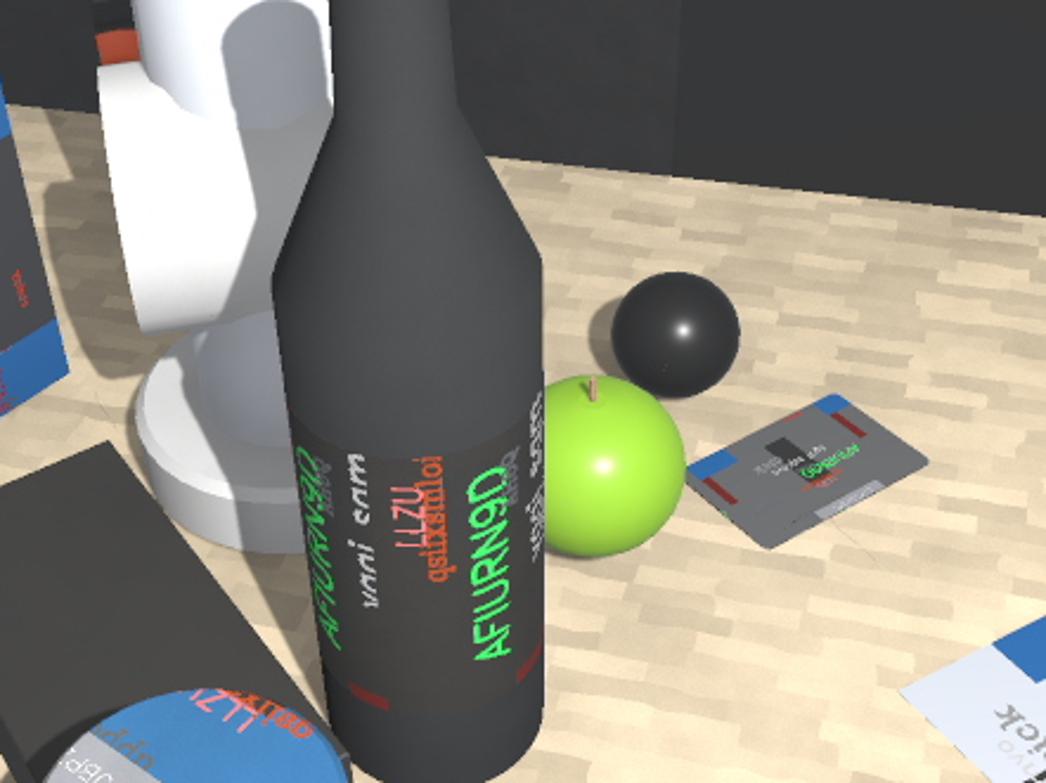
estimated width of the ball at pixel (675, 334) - 5.1 centimetres
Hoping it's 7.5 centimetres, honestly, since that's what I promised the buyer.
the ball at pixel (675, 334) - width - 5.1 centimetres
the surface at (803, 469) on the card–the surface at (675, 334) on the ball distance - 7.4 centimetres
